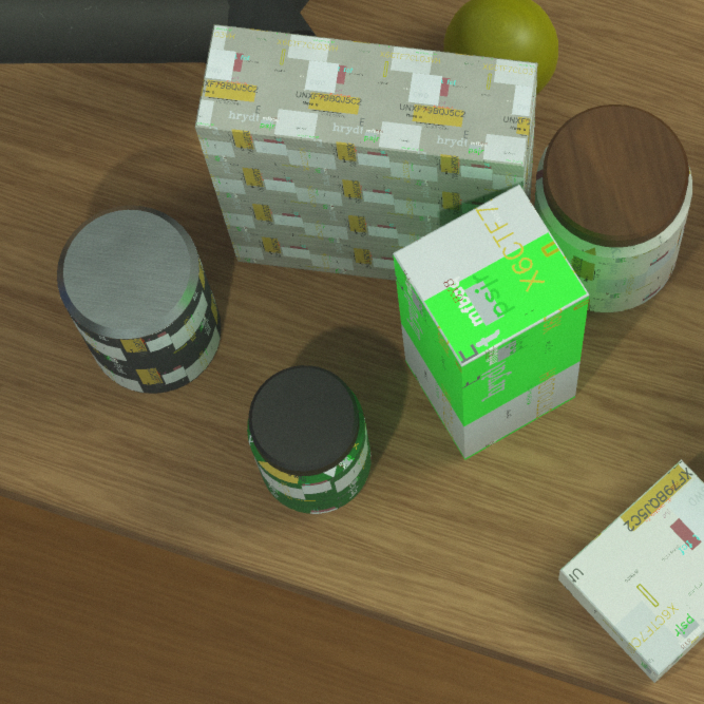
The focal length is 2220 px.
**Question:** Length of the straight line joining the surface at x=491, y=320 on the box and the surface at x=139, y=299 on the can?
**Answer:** 19.9 centimeters

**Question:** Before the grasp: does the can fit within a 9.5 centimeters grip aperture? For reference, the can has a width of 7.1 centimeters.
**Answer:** yep

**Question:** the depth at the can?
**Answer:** 115.3 centimeters

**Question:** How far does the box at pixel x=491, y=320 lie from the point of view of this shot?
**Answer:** 107.7 centimeters

